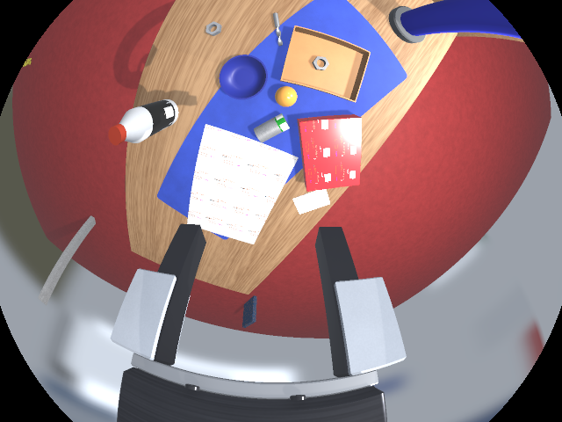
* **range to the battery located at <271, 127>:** 31.2 centimetres.
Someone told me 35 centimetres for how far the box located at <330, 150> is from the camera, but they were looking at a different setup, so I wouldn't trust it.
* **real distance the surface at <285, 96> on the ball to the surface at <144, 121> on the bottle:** 23.6 centimetres.
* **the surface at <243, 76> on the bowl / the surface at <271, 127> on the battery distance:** 11.6 centimetres.
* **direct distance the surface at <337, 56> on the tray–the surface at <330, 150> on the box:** 19.2 centimetres.
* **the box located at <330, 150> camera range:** 33.6 centimetres.
